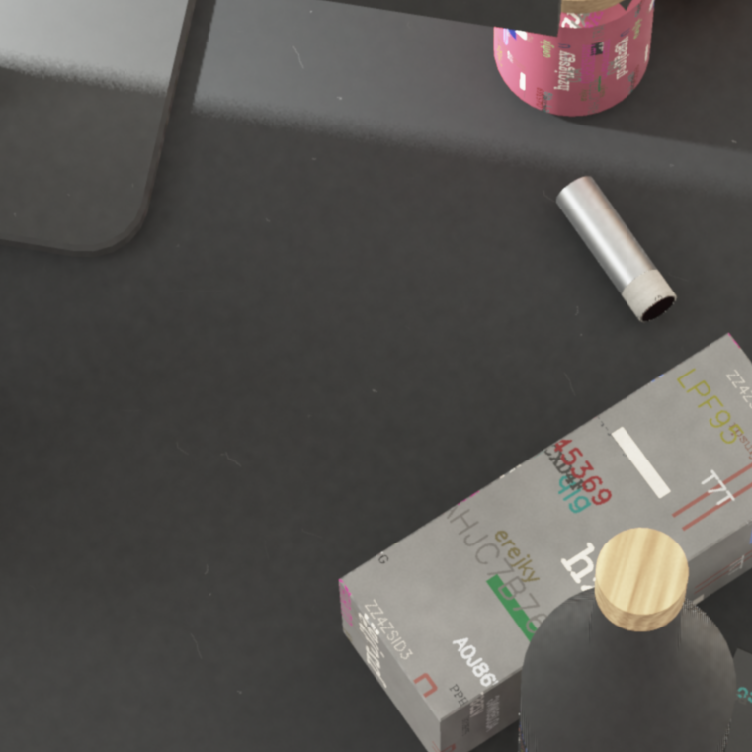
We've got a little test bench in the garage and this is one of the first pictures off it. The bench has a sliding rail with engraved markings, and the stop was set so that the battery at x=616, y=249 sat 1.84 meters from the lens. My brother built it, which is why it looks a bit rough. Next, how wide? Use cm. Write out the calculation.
Distance = 184.0 cm (from the question)
Edge pixels: (598, 261), (633, 236)
Apparent size = sqrt((633 - 598)^2 + (261 - 236)^2) = 43 px
Focal length ≈ 3920 px
True size = distance * apparent size / focal length = 184.0 * 43 / 3920 = 2.0 cm
